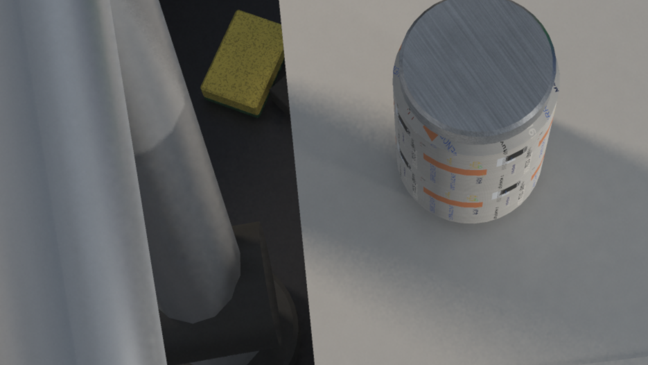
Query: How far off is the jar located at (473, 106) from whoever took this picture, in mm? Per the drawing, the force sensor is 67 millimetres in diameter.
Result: 688 mm
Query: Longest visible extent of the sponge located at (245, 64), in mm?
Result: 93 mm
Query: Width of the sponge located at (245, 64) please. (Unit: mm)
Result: 63 mm
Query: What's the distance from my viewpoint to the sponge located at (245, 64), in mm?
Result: 1286 mm
